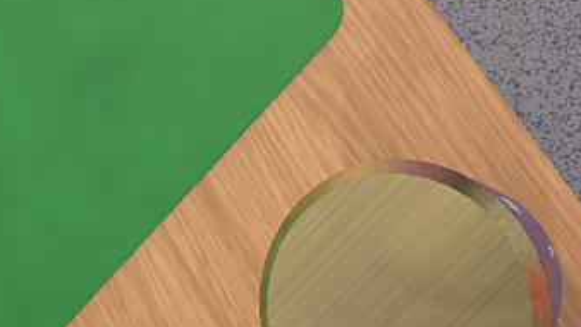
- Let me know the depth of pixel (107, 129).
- 0.348 m
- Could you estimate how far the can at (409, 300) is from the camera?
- 0.18 m
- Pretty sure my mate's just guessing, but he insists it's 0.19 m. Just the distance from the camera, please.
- 0.18 m
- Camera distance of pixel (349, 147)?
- 0.304 m
